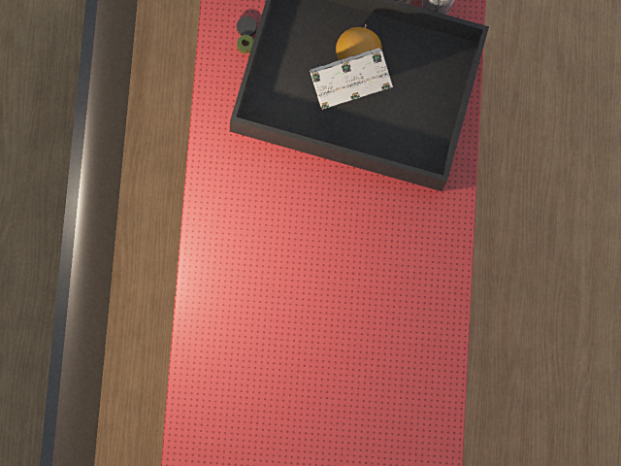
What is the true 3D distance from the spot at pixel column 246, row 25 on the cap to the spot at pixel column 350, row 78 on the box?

0.25 m.

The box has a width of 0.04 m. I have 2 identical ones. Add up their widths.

0.08 m.

